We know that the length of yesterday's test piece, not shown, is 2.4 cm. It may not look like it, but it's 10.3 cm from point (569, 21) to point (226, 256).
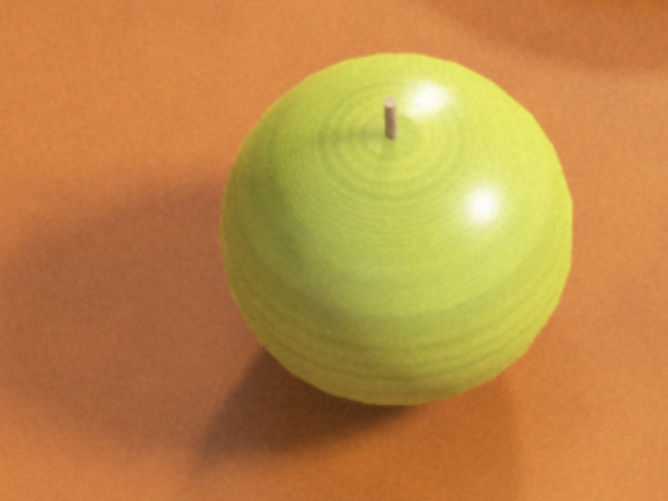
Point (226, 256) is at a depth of 38 cm.
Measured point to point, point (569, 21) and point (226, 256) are 10.3 cm apart.
